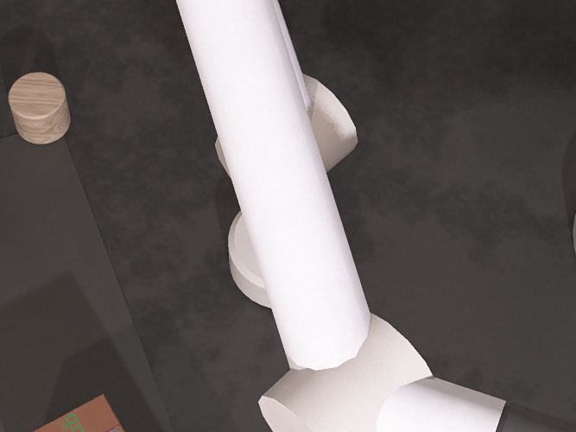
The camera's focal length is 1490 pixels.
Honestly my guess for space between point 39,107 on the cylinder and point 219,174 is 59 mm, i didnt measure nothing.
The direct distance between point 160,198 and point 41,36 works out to 166 mm.
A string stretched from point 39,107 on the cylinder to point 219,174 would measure 133 mm.
